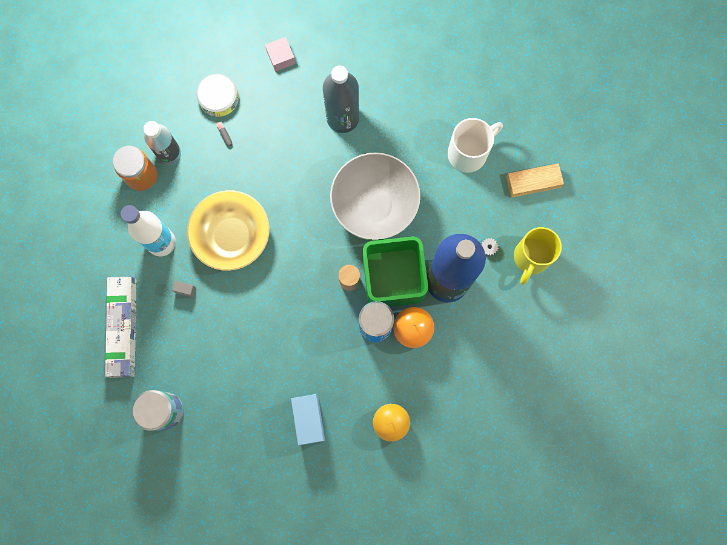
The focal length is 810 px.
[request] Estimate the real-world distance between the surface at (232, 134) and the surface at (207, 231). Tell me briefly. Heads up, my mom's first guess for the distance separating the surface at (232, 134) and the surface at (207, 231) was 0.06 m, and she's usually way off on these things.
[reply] My estimate is 0.21 m.
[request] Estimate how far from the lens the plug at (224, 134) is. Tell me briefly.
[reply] Depth: 1.7 m.
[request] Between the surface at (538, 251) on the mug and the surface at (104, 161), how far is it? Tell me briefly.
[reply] approx 0.92 m
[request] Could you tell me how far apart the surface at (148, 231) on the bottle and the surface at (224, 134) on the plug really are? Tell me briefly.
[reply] About 0.3 m.
